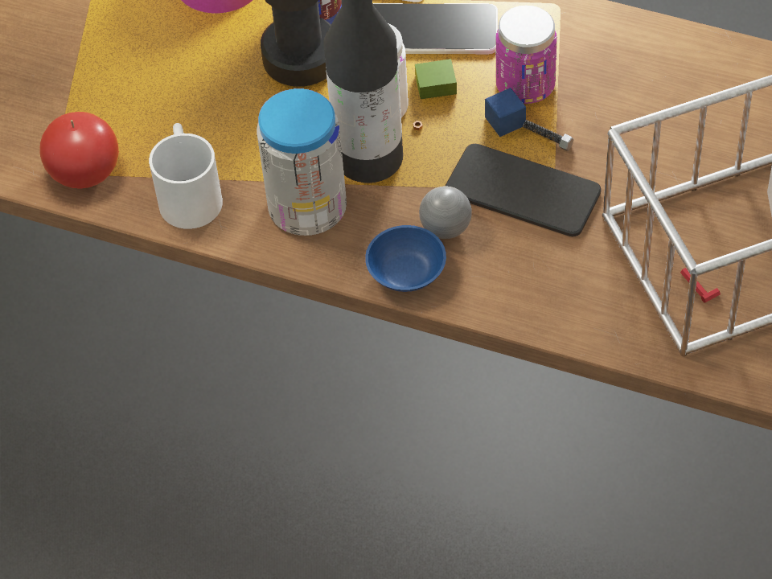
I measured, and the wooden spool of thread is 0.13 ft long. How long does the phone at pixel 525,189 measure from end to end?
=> Around 0.5 ft, longest side.
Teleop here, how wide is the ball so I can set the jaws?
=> Maybe 0.2 ft.
